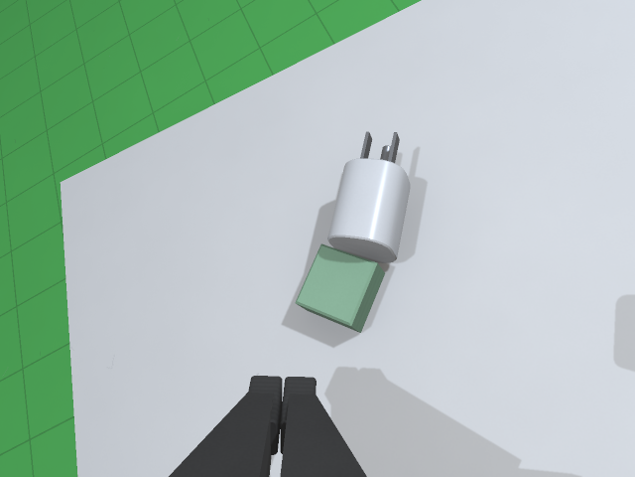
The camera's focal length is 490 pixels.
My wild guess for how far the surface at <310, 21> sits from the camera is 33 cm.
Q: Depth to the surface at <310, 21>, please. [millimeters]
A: around 289 mm
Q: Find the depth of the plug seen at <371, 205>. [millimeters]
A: around 196 mm
